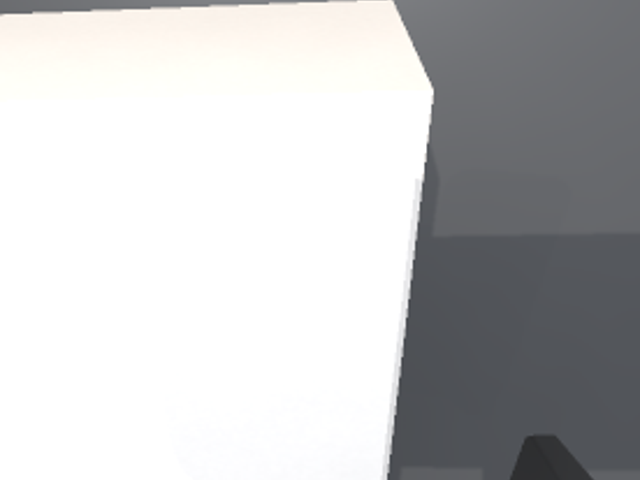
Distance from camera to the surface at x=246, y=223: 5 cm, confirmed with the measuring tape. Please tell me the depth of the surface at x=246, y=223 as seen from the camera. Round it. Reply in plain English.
The camera is 5 cm from the surface at x=246, y=223.
